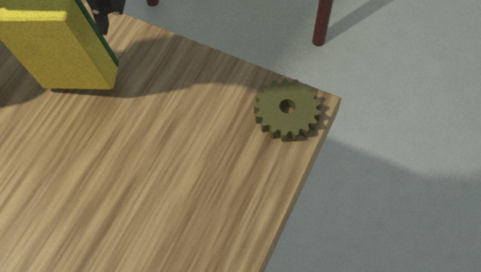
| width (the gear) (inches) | 2.3 |
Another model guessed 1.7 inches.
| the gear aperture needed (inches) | 2.3 |
